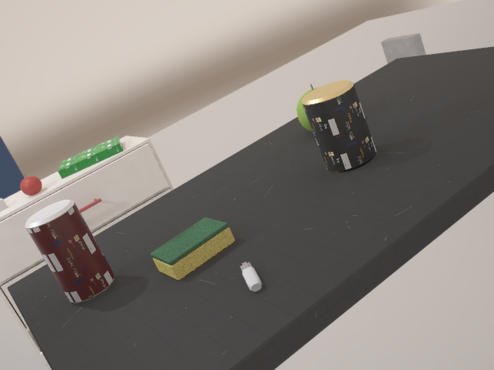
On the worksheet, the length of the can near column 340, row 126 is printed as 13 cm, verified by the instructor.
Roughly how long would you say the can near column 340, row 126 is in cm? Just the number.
13
